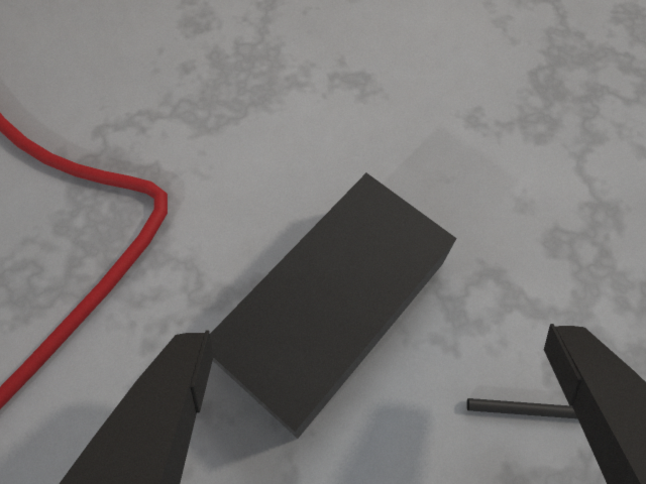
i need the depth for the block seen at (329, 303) Roughly 14.5cm
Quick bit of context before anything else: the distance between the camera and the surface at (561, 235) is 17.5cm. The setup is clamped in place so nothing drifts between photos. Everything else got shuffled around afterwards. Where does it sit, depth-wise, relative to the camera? 17.5cm
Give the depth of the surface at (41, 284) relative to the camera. Roughly 16.7cm
